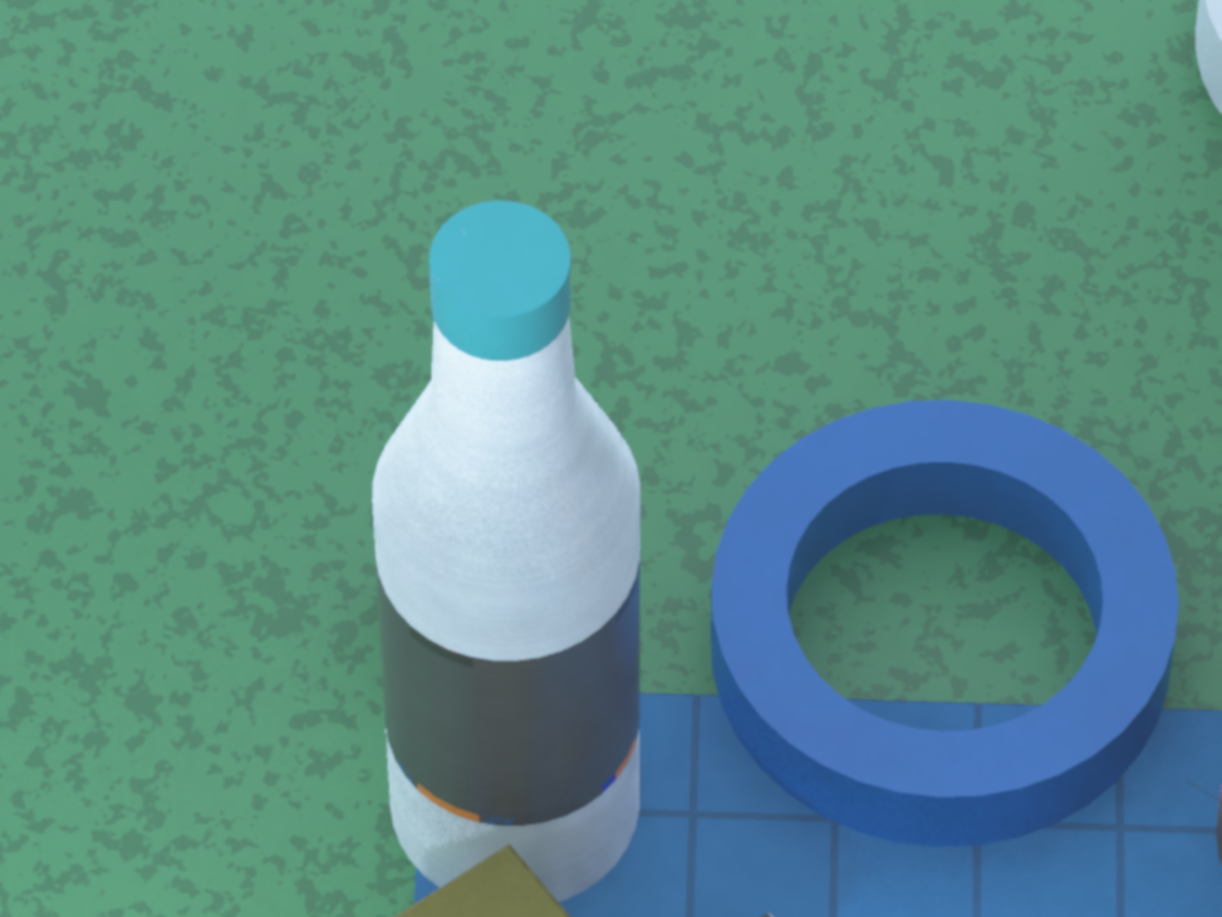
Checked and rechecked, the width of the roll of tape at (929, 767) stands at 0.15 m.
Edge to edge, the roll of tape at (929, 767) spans 0.15 m.
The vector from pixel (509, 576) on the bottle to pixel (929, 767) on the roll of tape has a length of 0.21 m.
